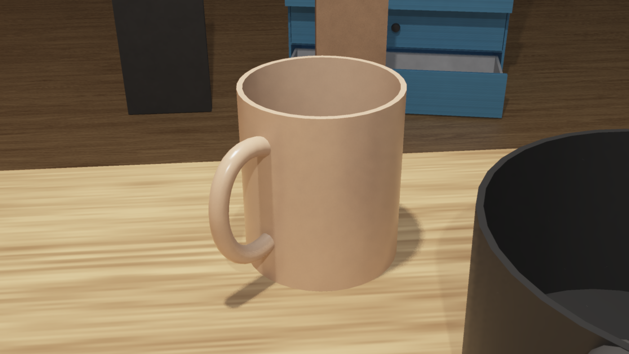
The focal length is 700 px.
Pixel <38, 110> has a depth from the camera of 2148 millimetres.
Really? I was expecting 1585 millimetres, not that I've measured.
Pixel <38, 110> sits 2148 millimetres from the camera.
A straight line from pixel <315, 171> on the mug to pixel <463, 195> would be 159 millimetres long.
